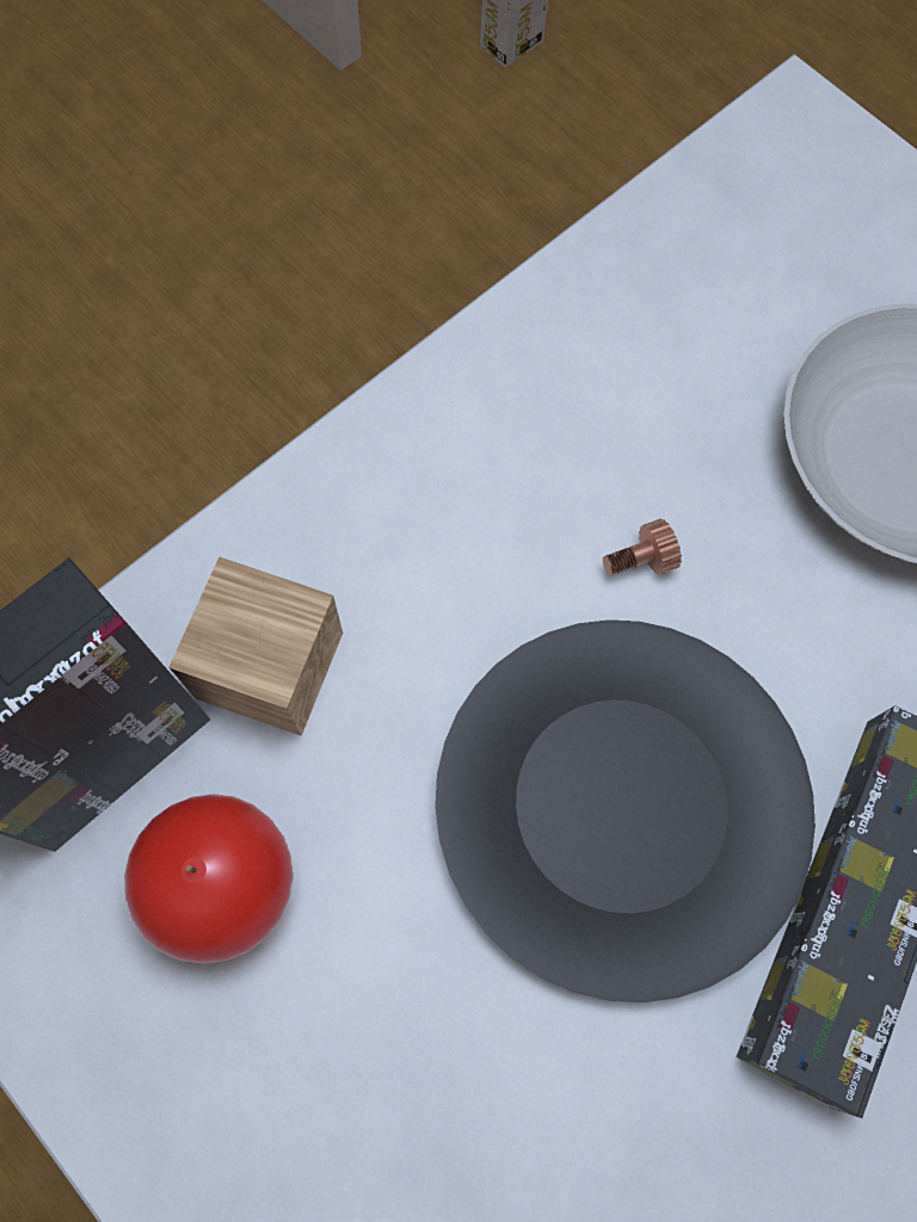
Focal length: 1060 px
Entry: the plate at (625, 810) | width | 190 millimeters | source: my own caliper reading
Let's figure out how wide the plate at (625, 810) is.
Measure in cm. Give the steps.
Physical size ~ 19.0 cm (from the question)
So the width is 19.0 cm.
